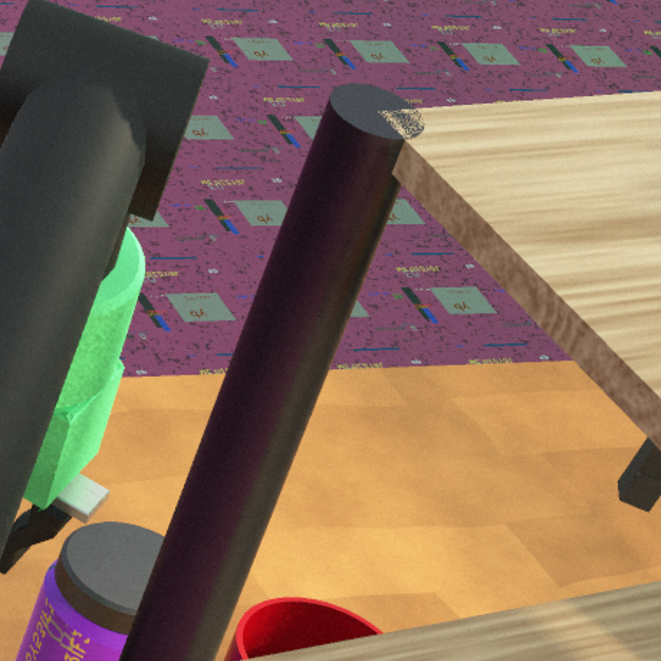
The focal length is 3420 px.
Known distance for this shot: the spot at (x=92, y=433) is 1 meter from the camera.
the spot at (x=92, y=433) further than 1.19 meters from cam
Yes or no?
No.
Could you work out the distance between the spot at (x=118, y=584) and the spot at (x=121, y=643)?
Approximately 0.02 meters.
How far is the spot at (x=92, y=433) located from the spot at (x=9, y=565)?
Approximately 0.06 meters.
